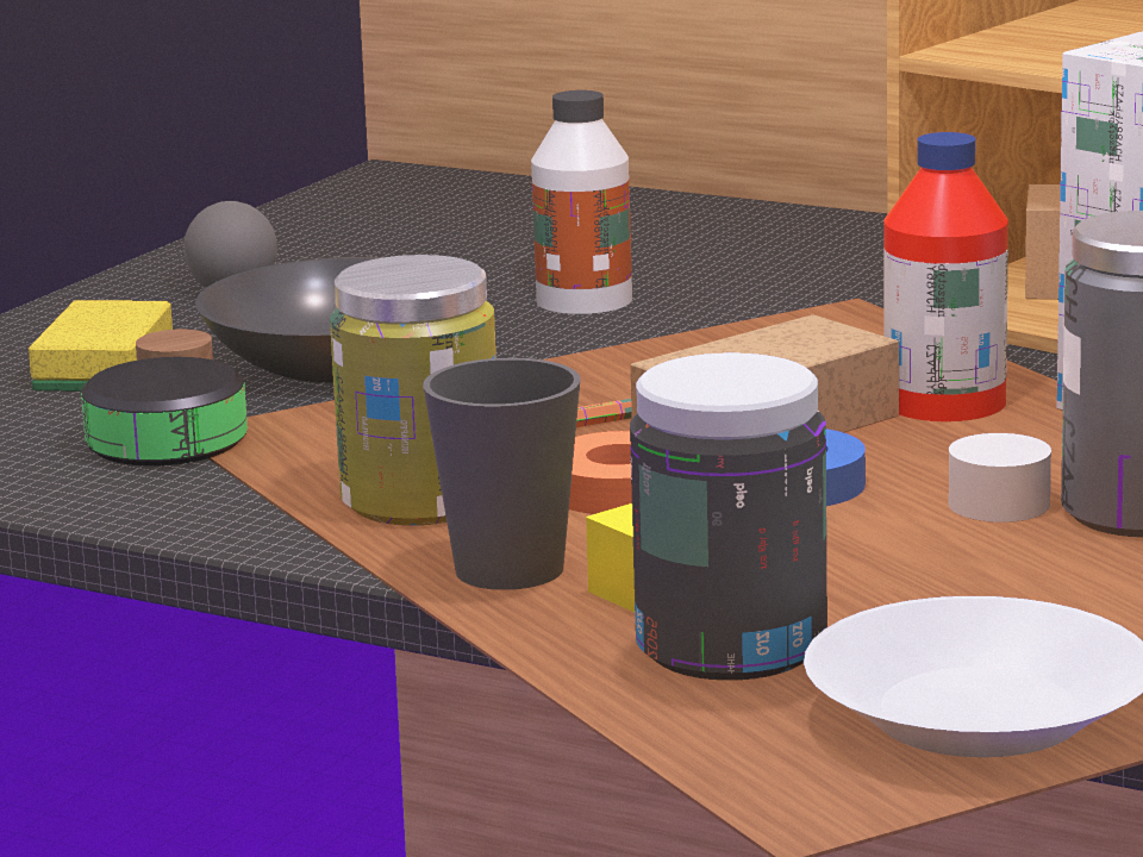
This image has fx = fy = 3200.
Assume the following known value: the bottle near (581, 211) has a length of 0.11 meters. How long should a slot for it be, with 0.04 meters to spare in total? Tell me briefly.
That would be 0.15 meters.
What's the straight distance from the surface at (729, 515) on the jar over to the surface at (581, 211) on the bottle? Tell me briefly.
I get 0.48 meters.
